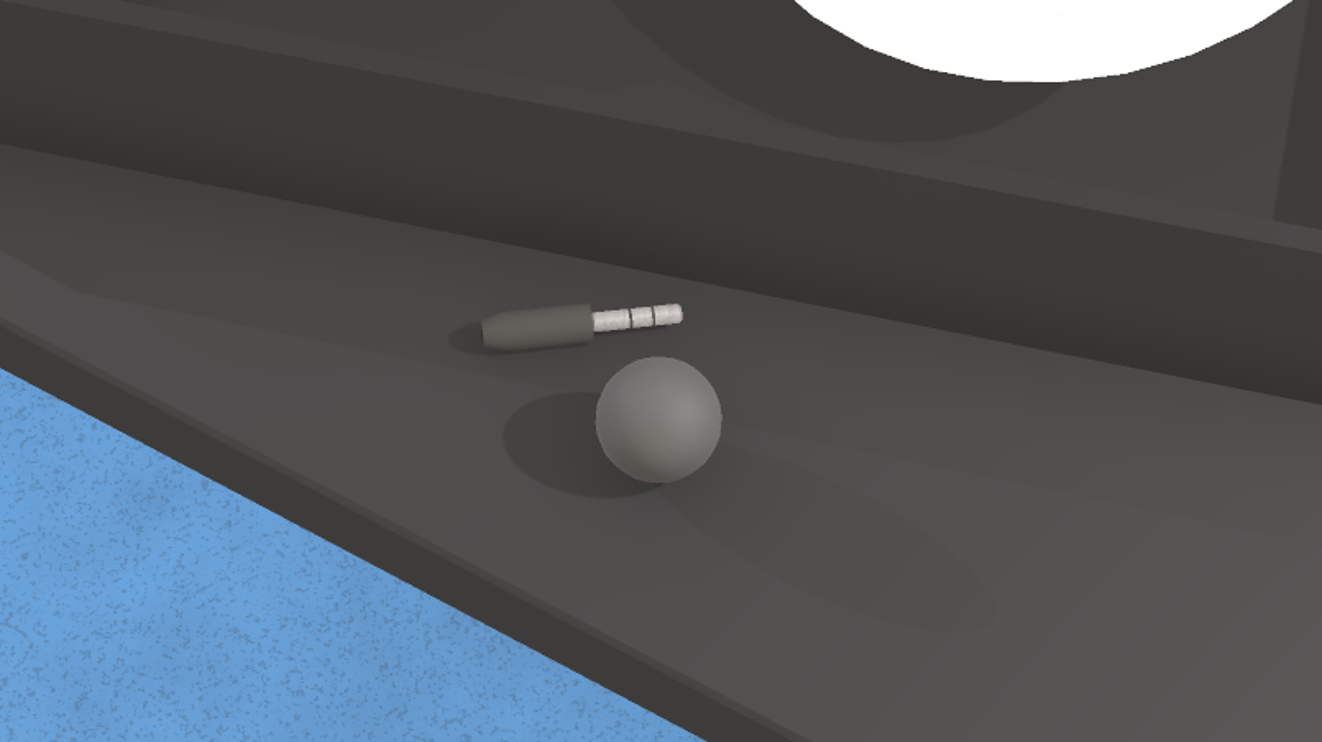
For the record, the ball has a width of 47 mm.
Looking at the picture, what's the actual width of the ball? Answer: 47 mm.
